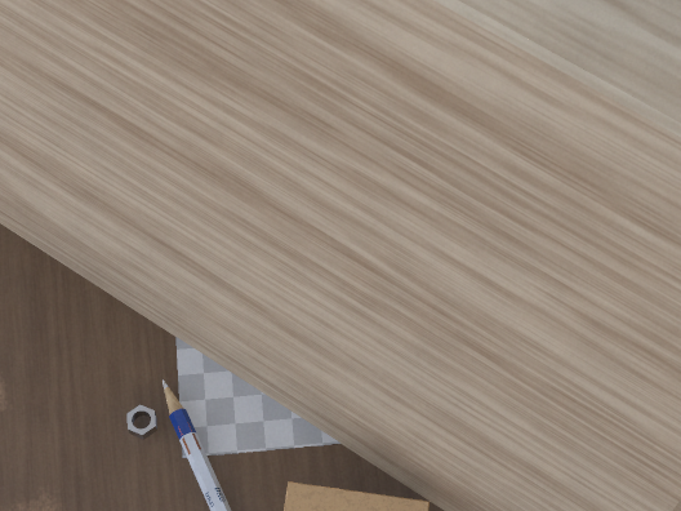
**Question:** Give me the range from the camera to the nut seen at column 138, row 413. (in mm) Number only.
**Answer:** 872

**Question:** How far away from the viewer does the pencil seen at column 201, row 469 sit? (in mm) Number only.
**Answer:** 852

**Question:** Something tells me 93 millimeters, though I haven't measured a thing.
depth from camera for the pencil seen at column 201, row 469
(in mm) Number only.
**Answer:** 852

